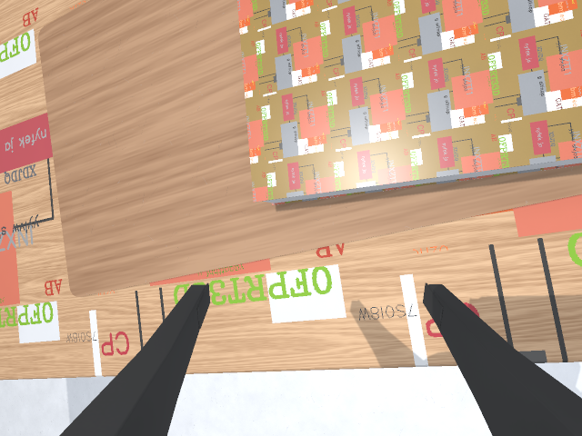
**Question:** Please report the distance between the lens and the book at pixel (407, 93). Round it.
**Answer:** 25 cm

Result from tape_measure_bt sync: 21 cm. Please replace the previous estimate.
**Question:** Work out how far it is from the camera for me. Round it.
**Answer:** 21 cm

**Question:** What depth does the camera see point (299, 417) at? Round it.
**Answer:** 81 cm

